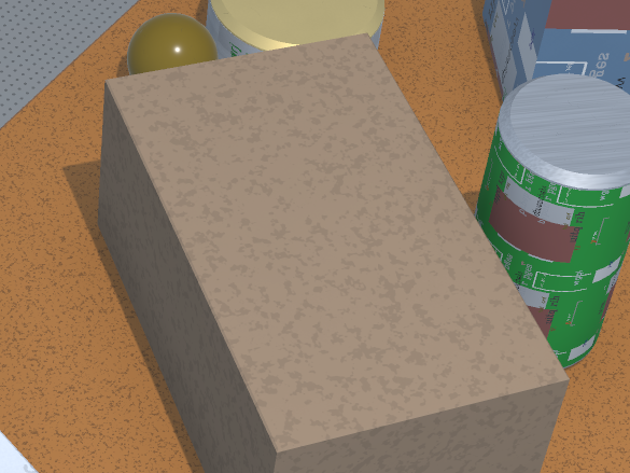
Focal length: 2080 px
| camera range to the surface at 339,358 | 77.8 centimeters |
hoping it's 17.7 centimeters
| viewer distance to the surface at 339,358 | 77.8 centimeters |
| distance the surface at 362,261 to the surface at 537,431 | 9.5 centimeters |
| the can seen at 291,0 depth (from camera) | 99.8 centimeters |
